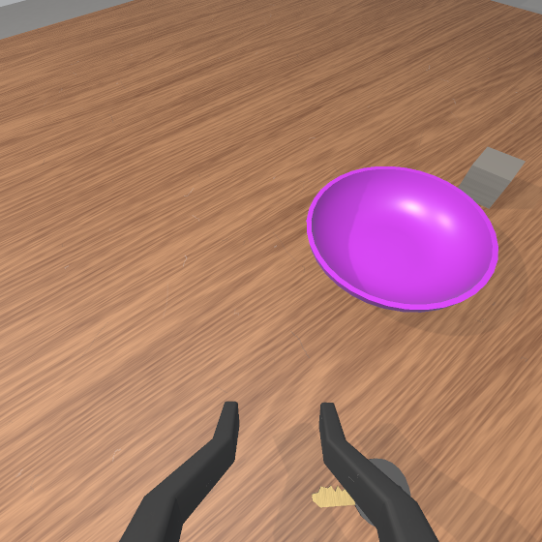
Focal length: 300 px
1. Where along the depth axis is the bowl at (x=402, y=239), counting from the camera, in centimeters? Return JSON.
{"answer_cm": 20.5}
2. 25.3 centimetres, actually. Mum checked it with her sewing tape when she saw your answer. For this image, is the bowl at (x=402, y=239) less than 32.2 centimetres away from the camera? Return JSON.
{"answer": true}
